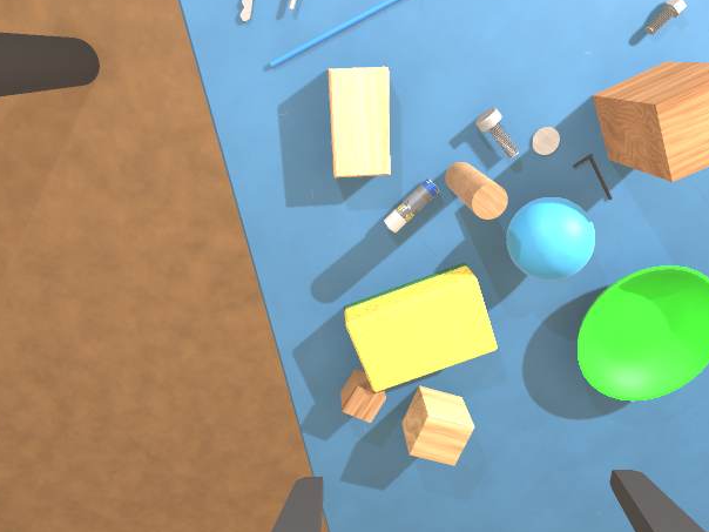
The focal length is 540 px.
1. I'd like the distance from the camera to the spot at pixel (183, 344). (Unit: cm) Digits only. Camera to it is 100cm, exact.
100
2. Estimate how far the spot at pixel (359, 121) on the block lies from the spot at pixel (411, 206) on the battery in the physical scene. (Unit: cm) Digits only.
6.2
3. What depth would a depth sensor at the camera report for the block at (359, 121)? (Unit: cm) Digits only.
29.4
